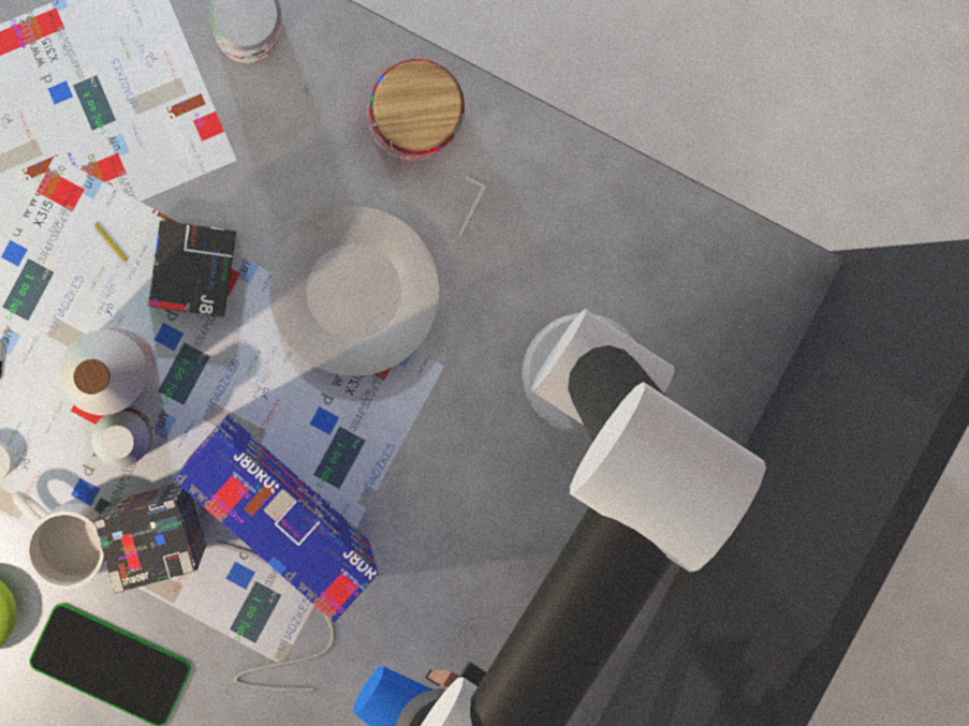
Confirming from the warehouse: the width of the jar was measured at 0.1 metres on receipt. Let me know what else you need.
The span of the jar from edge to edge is 0.1 metres.
